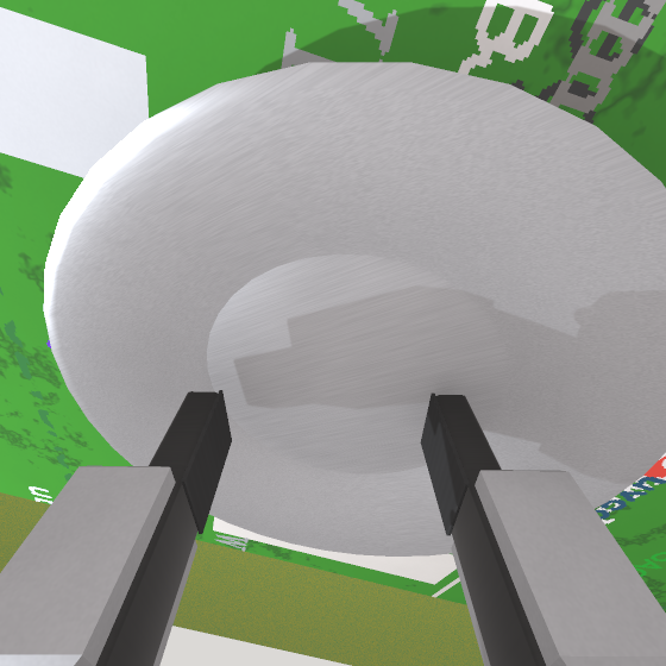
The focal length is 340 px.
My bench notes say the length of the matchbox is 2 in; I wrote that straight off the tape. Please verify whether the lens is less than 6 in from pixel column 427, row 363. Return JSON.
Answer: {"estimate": true}
